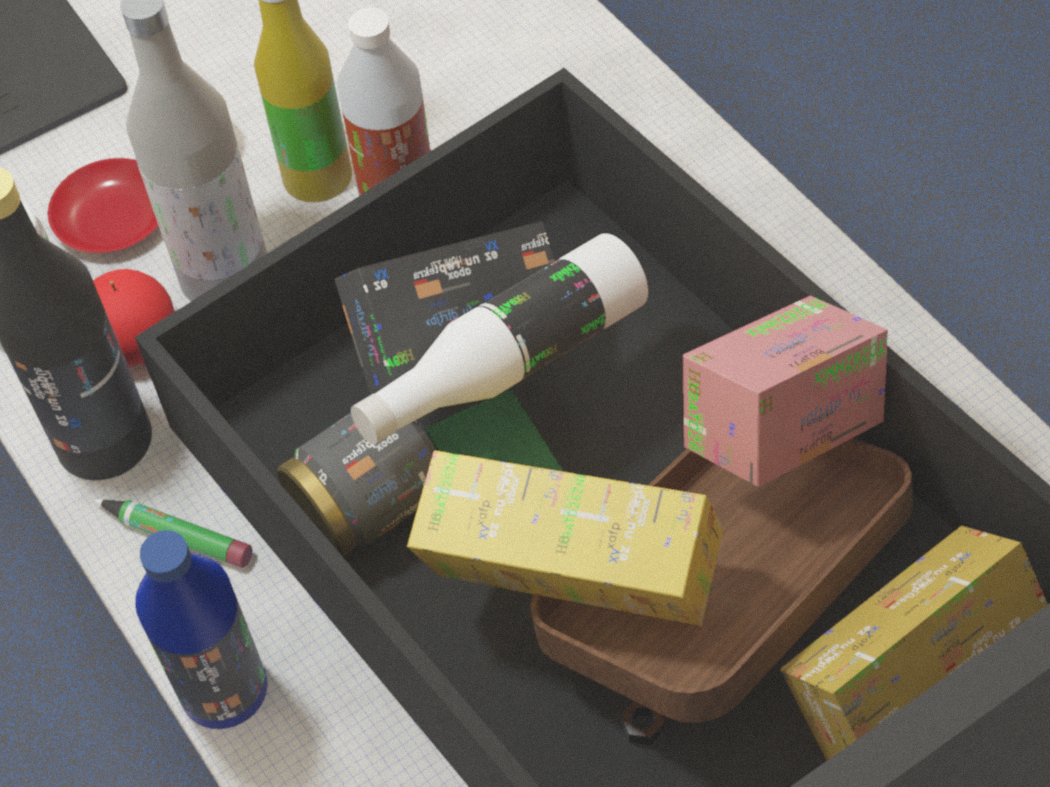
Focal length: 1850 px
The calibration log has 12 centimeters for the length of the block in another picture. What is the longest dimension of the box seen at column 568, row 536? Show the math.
Distance ≈ 121.6 cm
Edge pixels: (419, 506), (715, 563)
Apparent span = sqrt((715 - 419)^2 + (563 - 506)^2) = 301 px
Physical span = distance * apparent span / focal length = 121.6 * 301 / 1850 = 19.8 cm
